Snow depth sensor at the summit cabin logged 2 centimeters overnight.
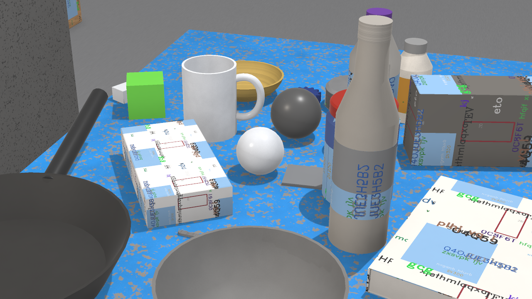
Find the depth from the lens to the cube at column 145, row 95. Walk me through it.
Physical size ≈ 4.9 cm
Edge pixels: (127, 96), (163, 94)
Size in pixels = √((163 − 127)² + (96 − 94)²) = 36 px
Focal length ≈ 720 px
Distance = focal length × physical size ÷ size in pixels = 720 × 4.9 ÷ 36 = 98.0 cm
